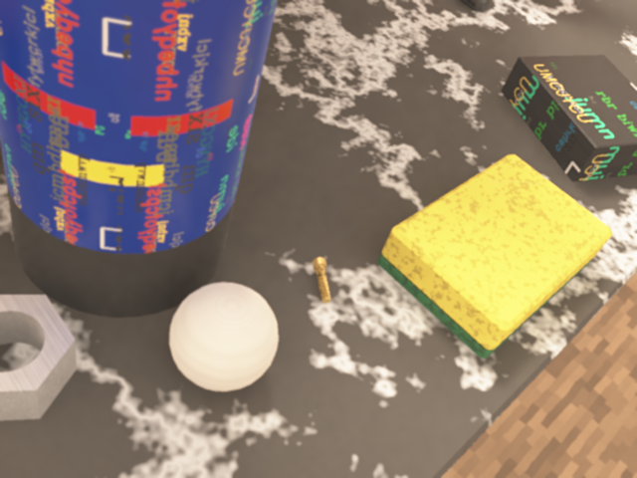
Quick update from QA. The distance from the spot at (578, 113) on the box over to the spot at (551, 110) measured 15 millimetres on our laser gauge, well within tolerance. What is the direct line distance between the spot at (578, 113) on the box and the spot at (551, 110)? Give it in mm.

15 millimetres

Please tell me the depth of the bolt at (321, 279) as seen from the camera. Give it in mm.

297 millimetres

